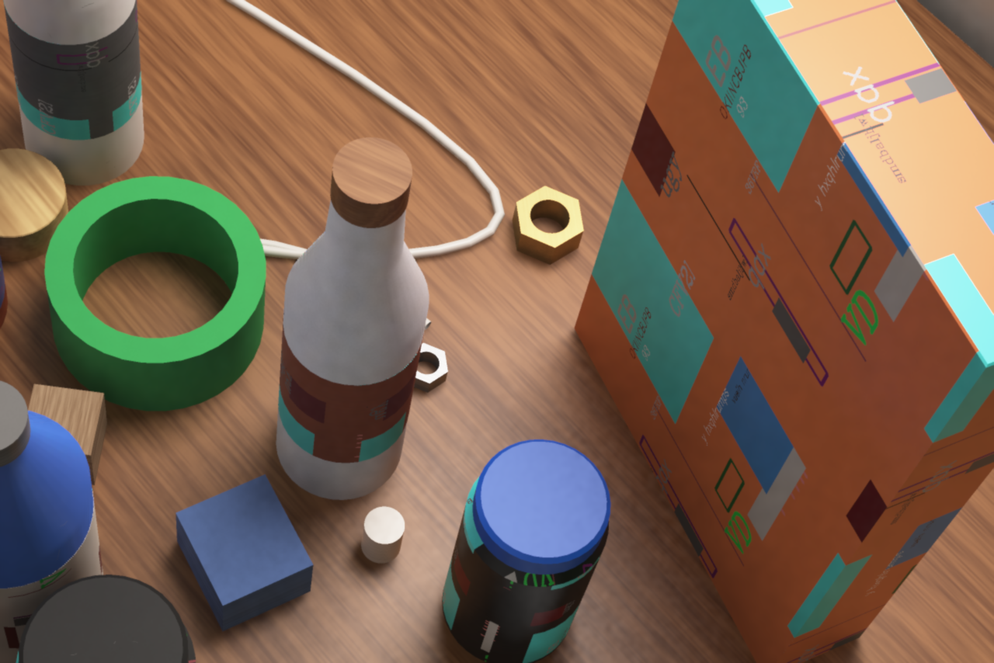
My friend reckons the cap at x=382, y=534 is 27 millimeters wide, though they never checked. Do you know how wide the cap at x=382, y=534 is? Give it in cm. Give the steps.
Distance from the camera ~ 89.2 cm
Edge pixels: (363, 531), (402, 538)
Span in the image = sqrt((402 - 363)**2 + (538 - 531)**2) = 40 px
Focal length ~ 1970 px
Physical span = distance from the camera * span in the image / focal length = 89.2 * 40 / 1970 = 1.8 cm
